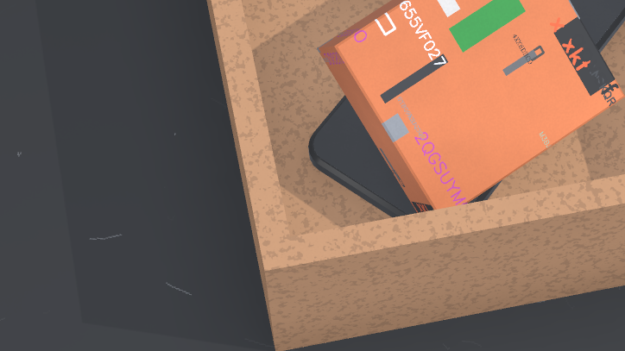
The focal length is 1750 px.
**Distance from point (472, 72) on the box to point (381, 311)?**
4 in.

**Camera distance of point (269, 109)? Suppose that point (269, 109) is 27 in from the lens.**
27 in.

